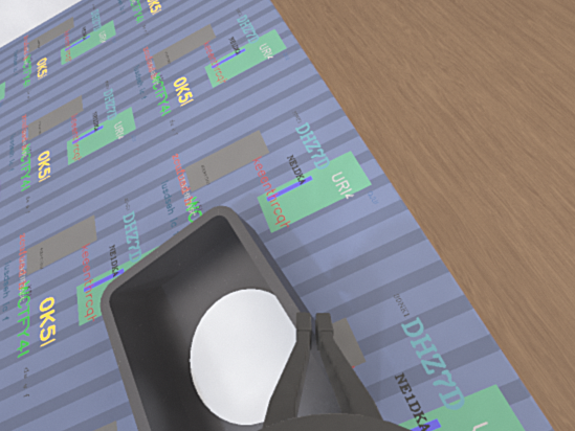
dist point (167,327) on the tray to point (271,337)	9 centimetres
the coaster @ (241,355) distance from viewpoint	20 centimetres
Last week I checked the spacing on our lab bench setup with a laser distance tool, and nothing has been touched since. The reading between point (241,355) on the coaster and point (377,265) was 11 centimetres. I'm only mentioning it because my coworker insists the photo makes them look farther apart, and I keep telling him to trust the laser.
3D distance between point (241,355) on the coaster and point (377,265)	11 centimetres
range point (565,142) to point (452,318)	131 centimetres
